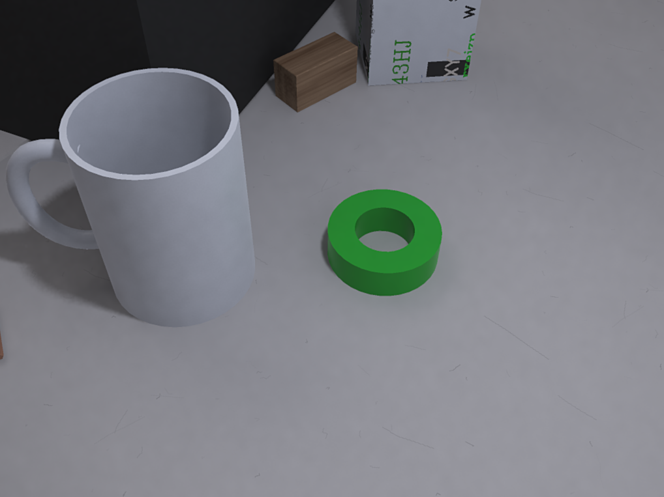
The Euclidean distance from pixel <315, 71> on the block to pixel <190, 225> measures 0.191 m.
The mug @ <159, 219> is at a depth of 0.299 m.
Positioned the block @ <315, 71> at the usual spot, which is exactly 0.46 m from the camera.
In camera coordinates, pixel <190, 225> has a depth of 0.308 m.
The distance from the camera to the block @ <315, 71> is 0.46 m.
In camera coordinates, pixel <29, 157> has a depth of 0.316 m.
